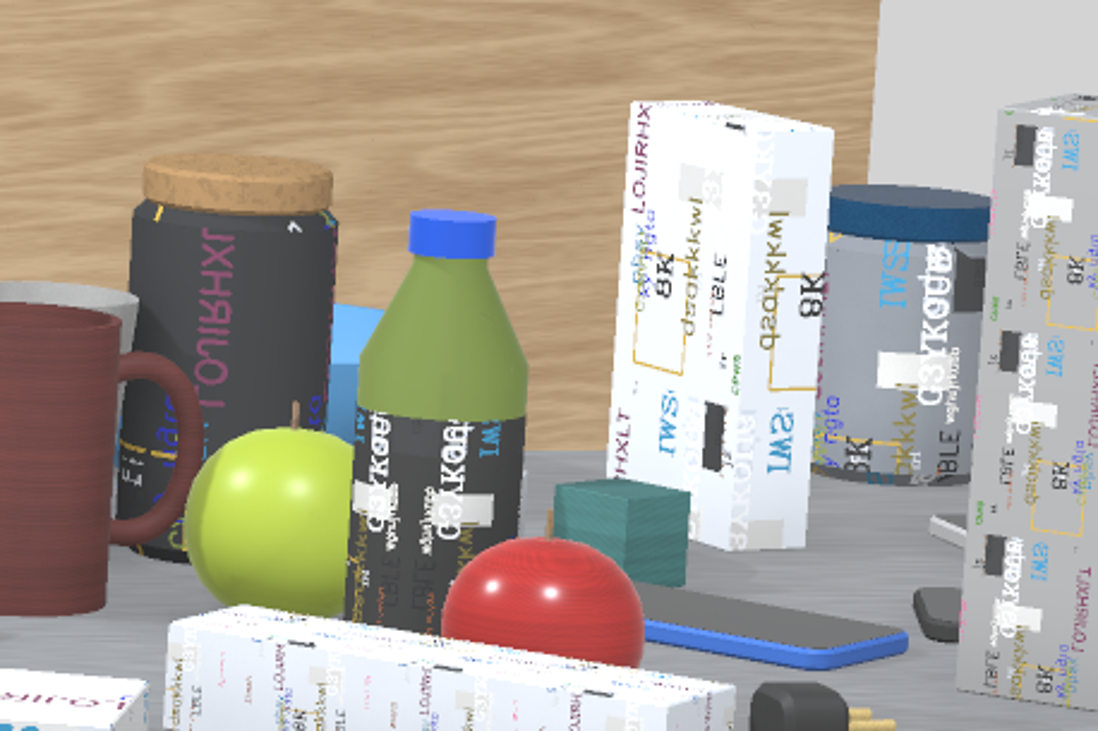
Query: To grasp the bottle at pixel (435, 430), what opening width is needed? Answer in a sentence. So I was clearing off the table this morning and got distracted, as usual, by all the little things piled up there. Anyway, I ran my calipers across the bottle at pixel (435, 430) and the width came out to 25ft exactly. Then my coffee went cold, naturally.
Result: I think there's been a mix-up: it looks like 0.2ft, not 25ft.
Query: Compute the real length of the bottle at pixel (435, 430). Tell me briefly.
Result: around 0.5ft
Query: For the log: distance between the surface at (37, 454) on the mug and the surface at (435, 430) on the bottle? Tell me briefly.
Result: 0.6ft or so.
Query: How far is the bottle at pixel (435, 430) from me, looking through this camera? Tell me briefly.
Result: 8.3ft or so.
